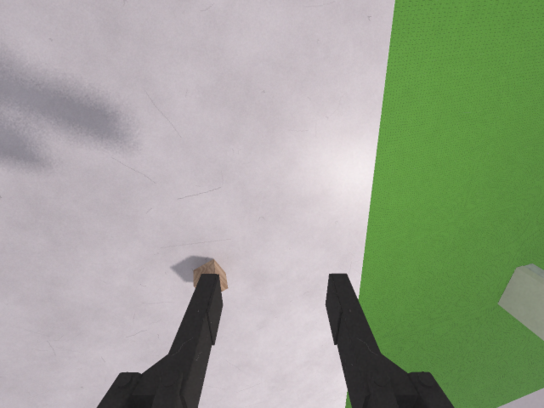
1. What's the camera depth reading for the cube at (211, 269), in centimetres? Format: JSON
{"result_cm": 24.8}
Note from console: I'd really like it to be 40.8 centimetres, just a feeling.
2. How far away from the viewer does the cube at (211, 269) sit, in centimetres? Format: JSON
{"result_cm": 24.8}
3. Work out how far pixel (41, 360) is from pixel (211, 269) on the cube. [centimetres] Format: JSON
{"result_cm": 20}
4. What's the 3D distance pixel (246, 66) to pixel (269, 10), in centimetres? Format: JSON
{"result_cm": 3.7}
